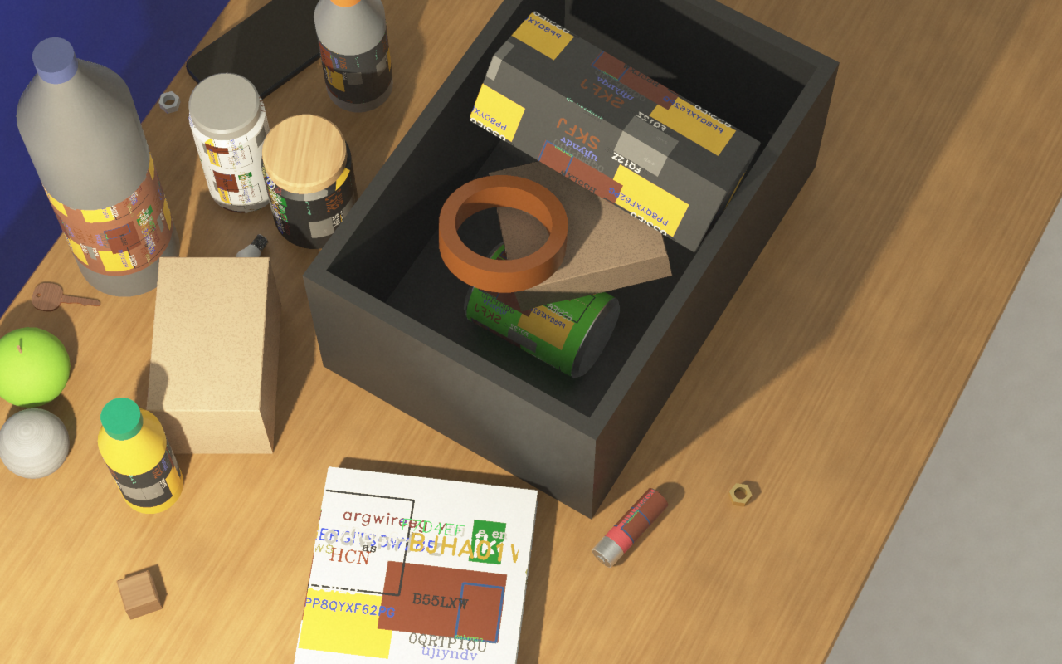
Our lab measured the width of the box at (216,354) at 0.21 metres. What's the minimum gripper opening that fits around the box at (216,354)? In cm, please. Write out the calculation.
Real span ≈ 21.0 cm (given)
So the width is 21.0 cm.
